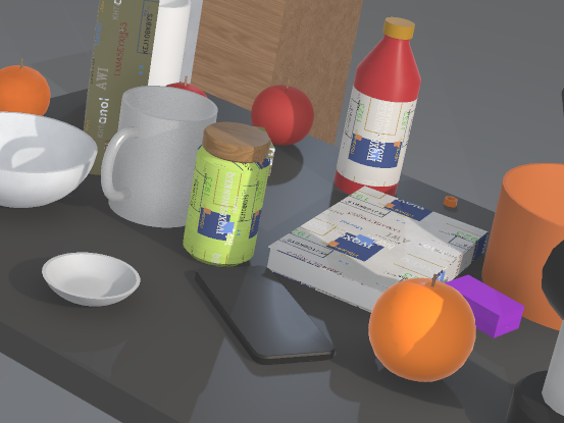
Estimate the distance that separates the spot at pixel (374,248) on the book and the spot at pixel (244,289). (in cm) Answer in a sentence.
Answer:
A string stretched from the spot at pixel (374,248) on the book to the spot at pixel (244,289) would measure 14.7 cm.
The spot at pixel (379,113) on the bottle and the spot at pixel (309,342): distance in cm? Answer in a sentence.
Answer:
The segment joining the spot at pixel (379,113) on the bottle and the spot at pixel (309,342) has a length of 34.5 cm.
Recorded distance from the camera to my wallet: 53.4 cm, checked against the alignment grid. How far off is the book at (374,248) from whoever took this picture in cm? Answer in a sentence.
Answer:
Along the camera's viewing axis, the book at (374,248) is 124.9 cm out.
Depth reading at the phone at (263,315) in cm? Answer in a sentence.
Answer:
The depth of the phone at (263,315) is 112.9 cm.
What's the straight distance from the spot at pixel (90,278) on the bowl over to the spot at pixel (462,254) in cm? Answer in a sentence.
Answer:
The 3D distance between the spot at pixel (90,278) on the bowl and the spot at pixel (462,254) comes to 34.9 cm.
